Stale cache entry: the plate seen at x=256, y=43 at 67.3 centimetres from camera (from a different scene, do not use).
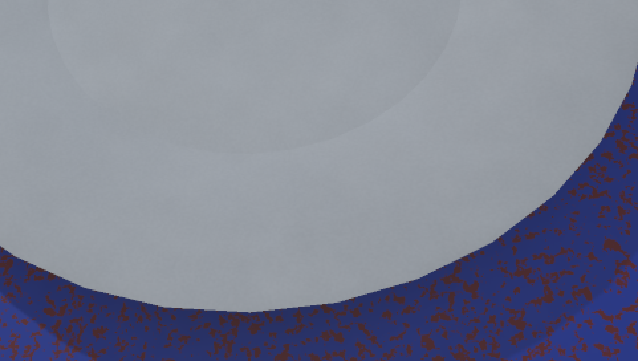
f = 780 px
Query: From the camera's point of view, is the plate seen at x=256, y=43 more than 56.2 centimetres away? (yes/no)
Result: No
